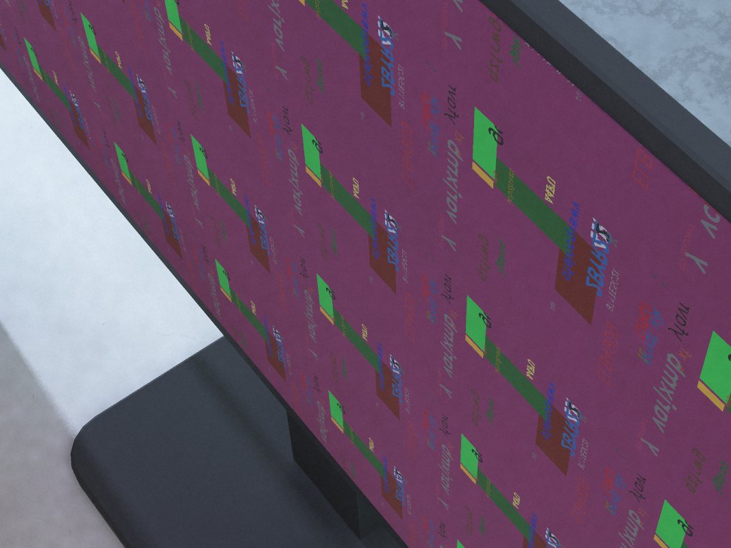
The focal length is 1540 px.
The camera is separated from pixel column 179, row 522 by 74.1 cm.
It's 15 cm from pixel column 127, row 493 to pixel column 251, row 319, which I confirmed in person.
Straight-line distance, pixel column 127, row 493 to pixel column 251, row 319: 15 cm.
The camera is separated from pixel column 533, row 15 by 31.5 cm.
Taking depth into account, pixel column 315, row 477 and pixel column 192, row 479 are 6 cm apart.
